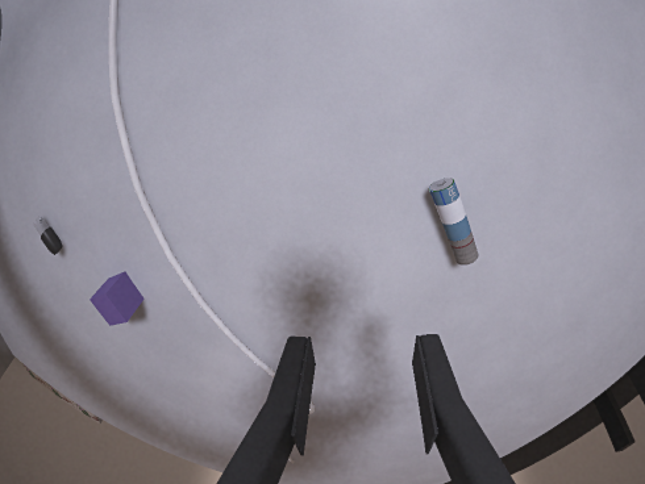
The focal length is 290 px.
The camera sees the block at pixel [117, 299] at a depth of 18.9 cm.
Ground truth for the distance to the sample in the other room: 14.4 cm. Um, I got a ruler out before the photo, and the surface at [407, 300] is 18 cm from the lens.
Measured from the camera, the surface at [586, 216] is 13.3 cm away.
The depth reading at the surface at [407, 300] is 18 cm.
